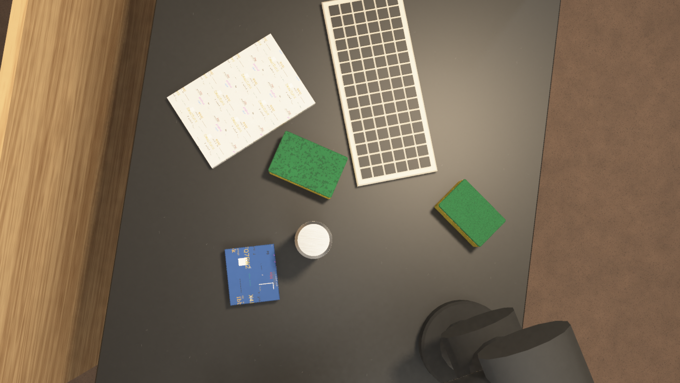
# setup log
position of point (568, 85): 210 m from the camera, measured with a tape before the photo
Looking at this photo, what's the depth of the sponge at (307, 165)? 117.1 cm
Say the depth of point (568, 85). About 209 cm, going by the photo. Is 210 m a typo?
